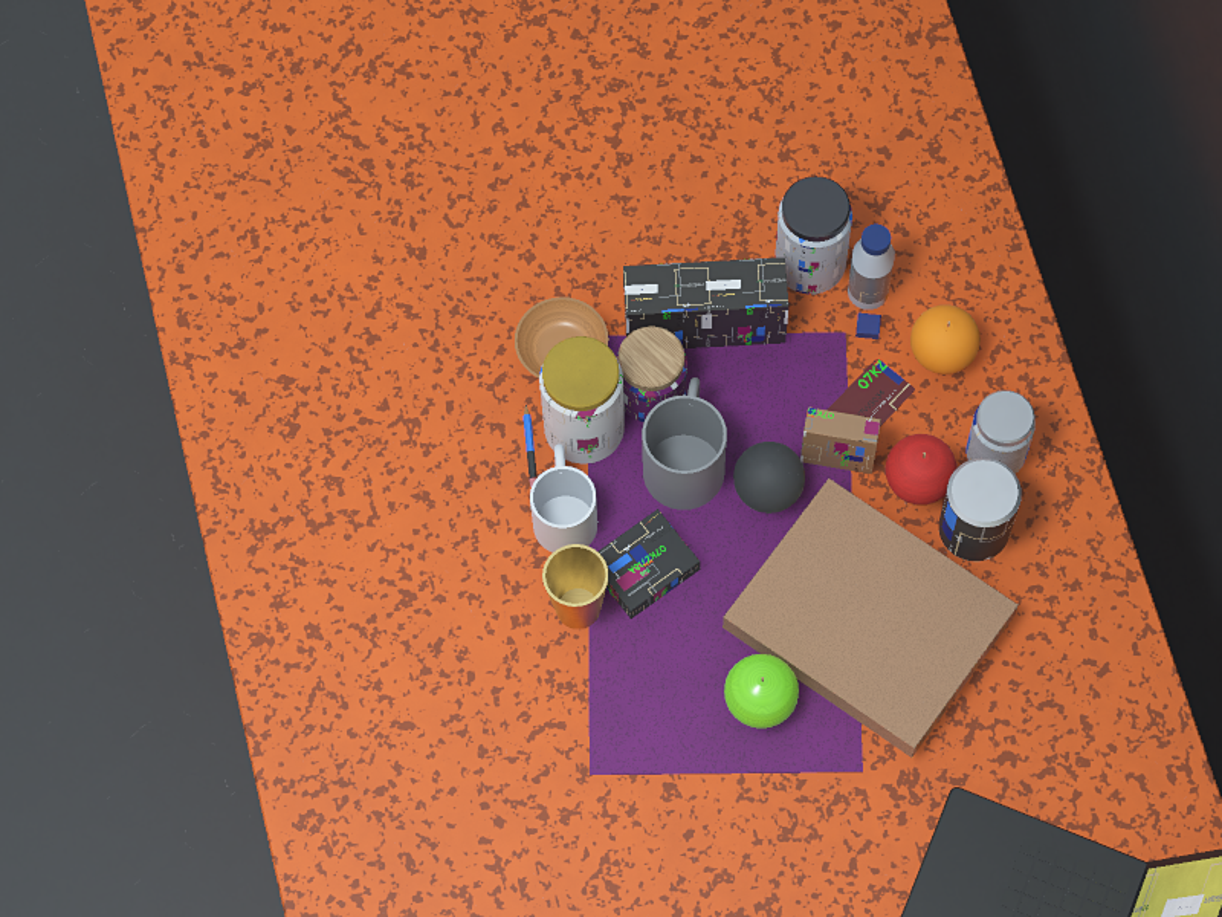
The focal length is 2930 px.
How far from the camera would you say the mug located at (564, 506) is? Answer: Roughly 3.04m.
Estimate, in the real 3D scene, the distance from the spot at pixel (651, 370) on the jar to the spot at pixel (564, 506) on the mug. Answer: Roughly 0.17m.
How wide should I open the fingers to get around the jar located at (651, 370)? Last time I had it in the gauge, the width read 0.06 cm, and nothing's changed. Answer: I think there's been a mix-up: it looks like 0.06m, not 0.06 cm.
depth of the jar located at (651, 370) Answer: Roughly 2.99m.
